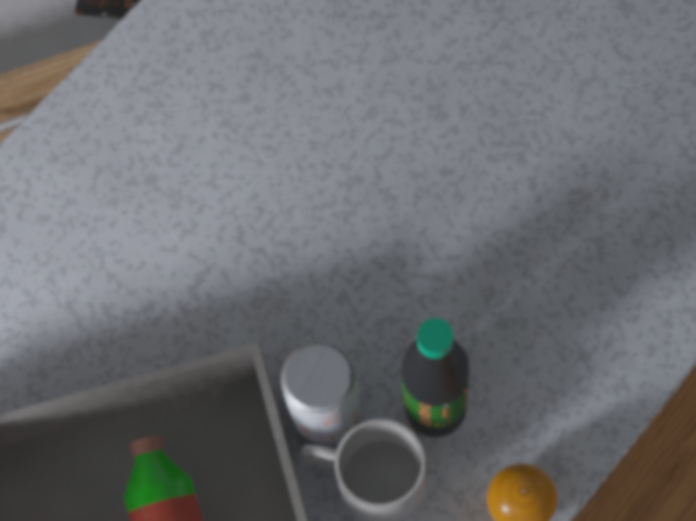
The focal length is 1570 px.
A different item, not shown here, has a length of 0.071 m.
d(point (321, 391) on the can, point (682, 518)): 1.1 m
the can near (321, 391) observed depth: 1.4 m
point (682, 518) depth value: 2.3 m
